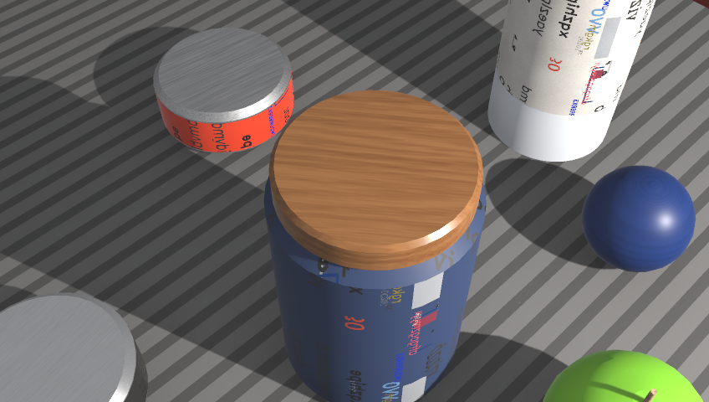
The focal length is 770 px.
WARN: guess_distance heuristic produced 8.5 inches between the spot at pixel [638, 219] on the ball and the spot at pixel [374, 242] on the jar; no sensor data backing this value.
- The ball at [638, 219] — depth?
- About 15 inches
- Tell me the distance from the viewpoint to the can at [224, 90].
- About 18.1 inches
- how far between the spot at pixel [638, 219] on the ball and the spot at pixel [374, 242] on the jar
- About 6.9 inches
